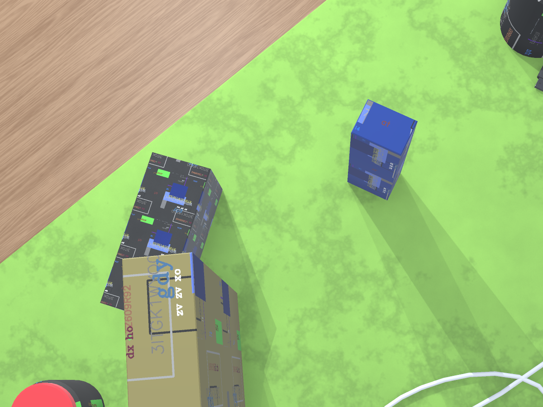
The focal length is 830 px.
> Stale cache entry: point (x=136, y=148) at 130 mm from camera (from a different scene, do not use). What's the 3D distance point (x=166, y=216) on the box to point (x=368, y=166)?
About 209 mm apart.
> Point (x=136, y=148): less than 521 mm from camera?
no
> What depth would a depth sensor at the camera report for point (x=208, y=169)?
843 mm.
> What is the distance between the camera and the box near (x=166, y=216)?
The depth is 836 mm.
